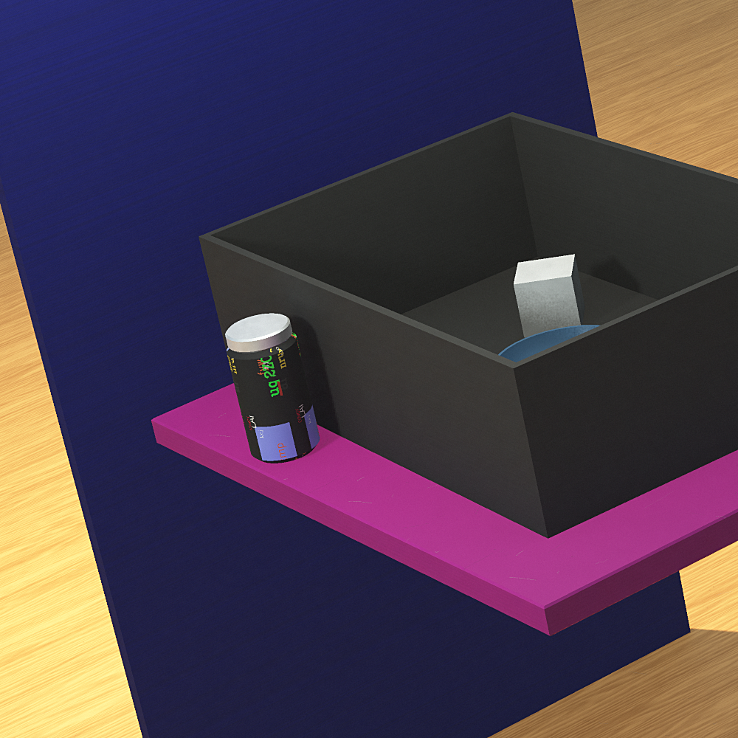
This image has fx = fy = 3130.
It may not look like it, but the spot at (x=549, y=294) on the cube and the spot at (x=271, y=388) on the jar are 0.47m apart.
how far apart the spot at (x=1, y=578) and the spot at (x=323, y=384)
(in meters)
About 2.17m.
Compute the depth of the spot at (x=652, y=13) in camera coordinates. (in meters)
About 8.9m.
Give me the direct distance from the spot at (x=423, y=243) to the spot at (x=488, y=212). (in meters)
About 0.12m.
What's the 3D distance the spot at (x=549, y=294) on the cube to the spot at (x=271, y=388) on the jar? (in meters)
0.47m.
